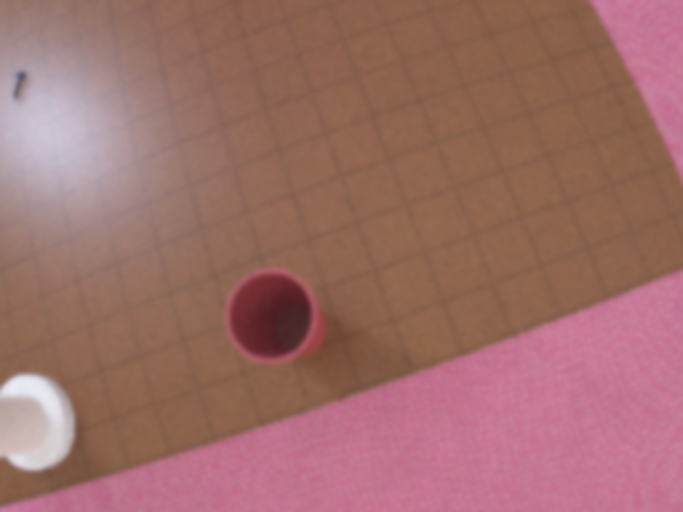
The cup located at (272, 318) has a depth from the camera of 51.9 cm.
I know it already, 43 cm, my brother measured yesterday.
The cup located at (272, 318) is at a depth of 43 cm.
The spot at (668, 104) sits 109 cm from the camera.
